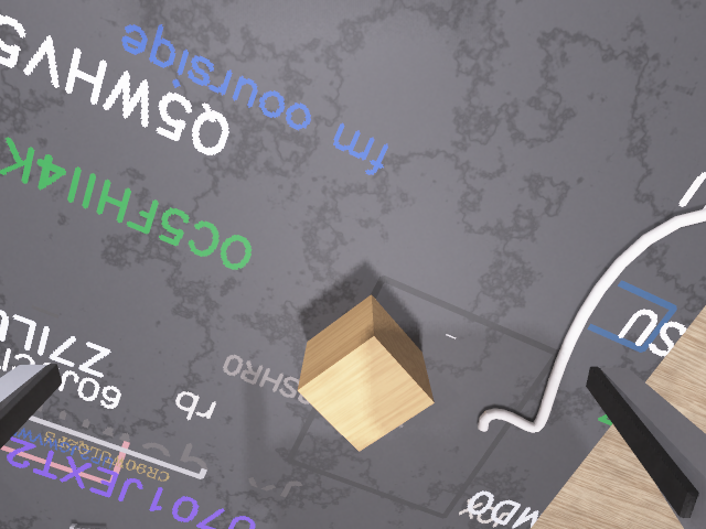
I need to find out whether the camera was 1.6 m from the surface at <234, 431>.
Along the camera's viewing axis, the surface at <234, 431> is 0.288 m out.
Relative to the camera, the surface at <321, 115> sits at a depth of 0.224 m.
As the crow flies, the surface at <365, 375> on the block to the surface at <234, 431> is 0.113 m.
